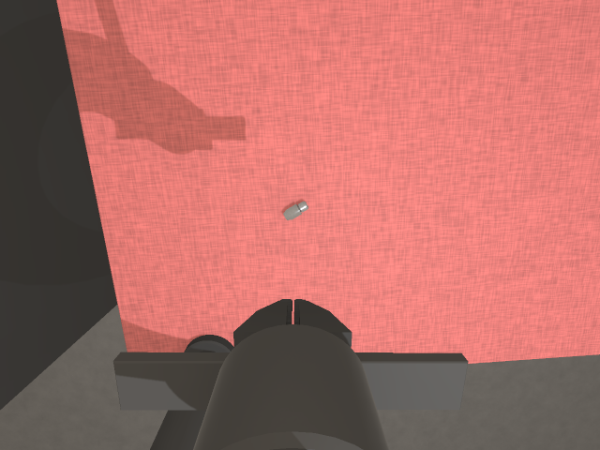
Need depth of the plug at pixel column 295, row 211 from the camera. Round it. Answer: 0.46 m
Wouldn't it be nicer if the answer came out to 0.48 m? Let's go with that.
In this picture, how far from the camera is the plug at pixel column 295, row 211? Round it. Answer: 0.46 m
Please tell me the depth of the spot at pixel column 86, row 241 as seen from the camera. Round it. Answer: 0.76 m
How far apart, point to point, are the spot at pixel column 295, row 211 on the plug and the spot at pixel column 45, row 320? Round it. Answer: 0.57 m
